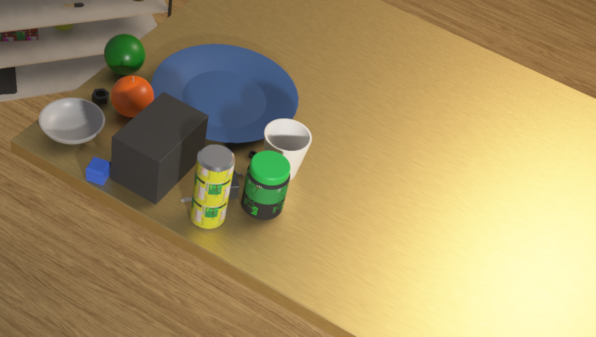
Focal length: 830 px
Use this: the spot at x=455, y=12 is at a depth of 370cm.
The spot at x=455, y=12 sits 370cm from the camera.
